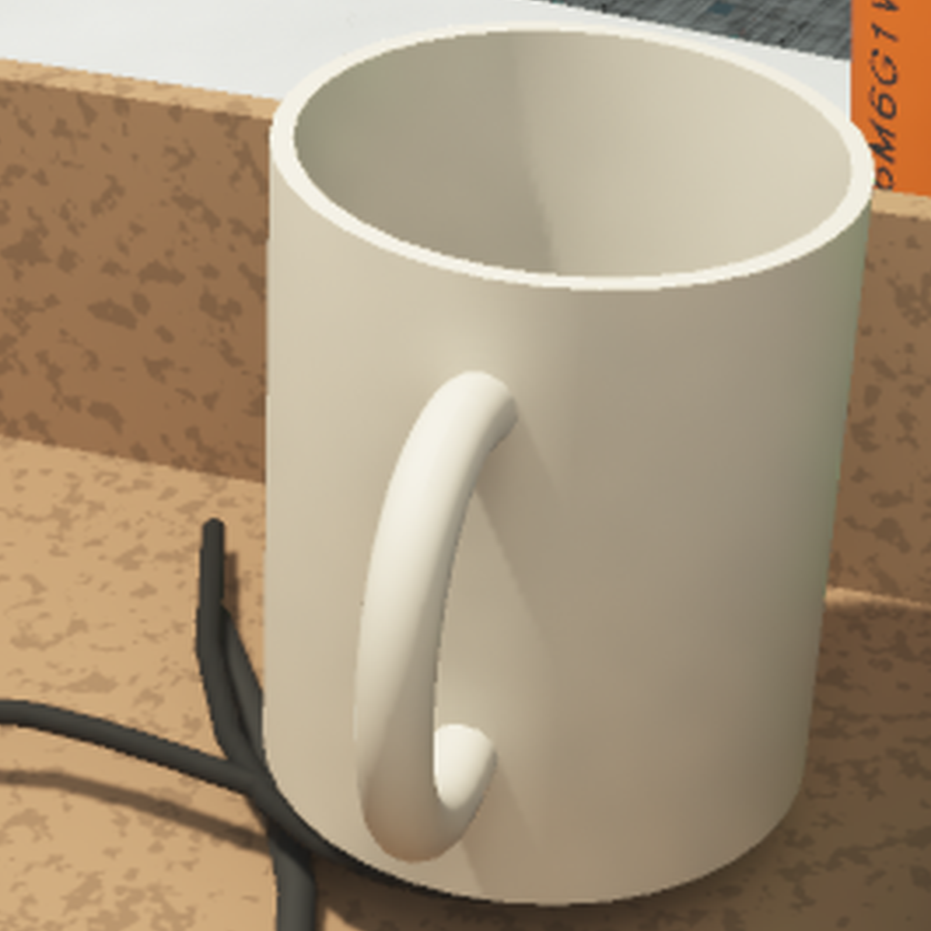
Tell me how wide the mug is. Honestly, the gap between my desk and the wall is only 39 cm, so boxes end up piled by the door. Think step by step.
Depth ≈ 45.5 cm
Endpoints: (268, 457), (839, 467)
Apparent size = √((839 - 268)² + (467 - 457)²) = 571 px
Focal length ≈ 3340 px
Actual size = depth · apparent size / focal length = 45.5 · 571 / 3340 = 7.8 cm
